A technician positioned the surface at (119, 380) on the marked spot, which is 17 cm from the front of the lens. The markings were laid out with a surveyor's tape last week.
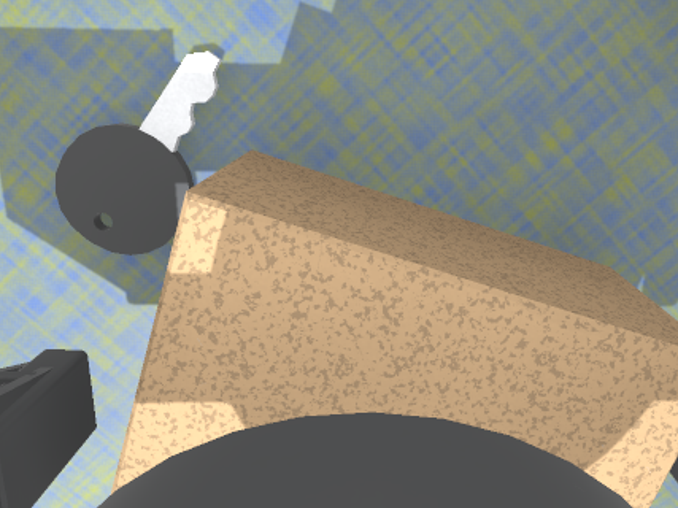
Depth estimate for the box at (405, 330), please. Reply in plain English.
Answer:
The camera is separated from the box at (405, 330) by 10 cm.
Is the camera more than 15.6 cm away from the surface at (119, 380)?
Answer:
yes
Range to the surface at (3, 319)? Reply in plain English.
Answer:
The camera sees the surface at (3, 319) at a depth of 16.6 cm.
